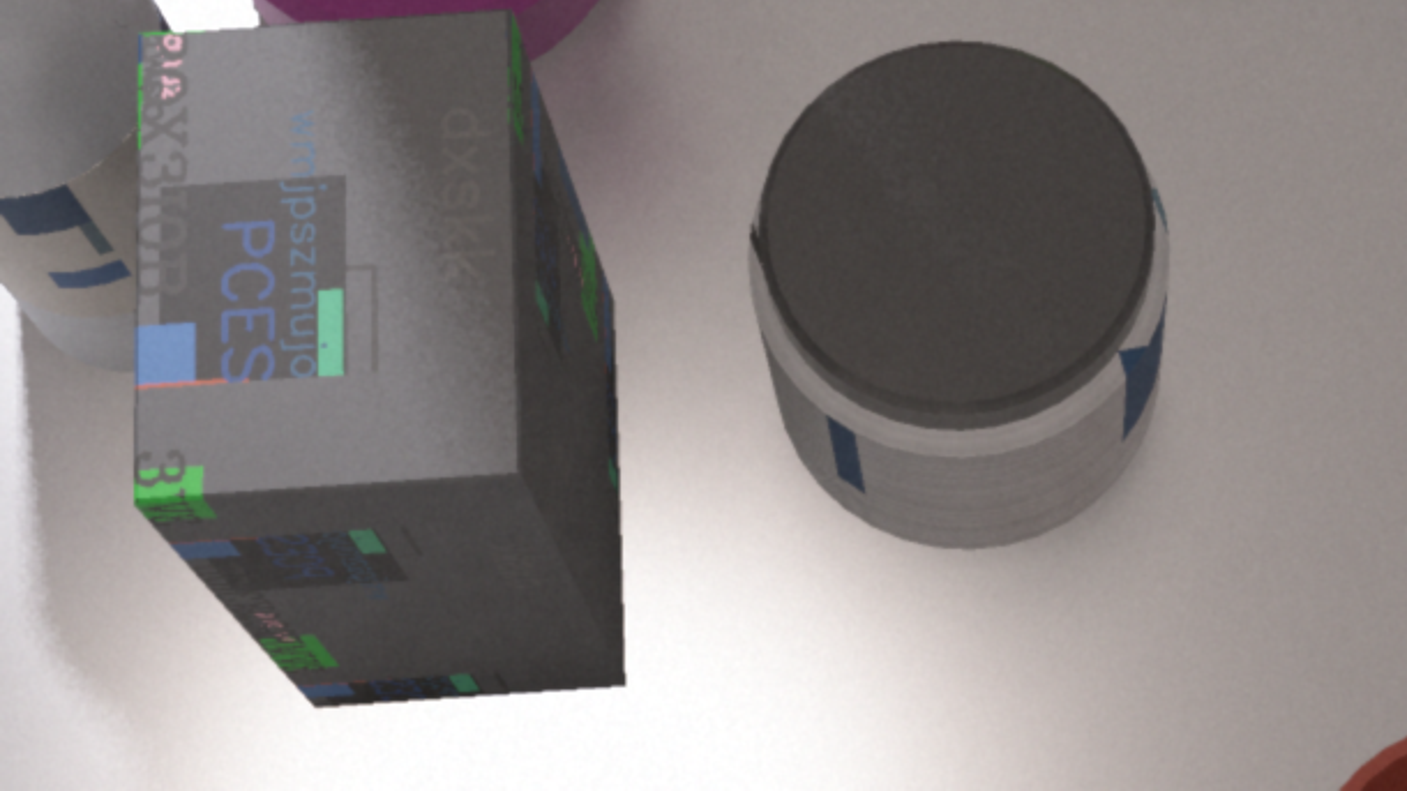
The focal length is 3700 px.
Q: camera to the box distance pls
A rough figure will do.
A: 65 centimetres
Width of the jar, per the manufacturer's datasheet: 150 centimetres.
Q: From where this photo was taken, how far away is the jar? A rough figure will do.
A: 73 centimetres
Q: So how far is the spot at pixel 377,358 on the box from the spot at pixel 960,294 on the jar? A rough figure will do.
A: 13 centimetres
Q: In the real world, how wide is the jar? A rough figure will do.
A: About 8 centimetres, going by the photo. Is 150 centimetres a typo?
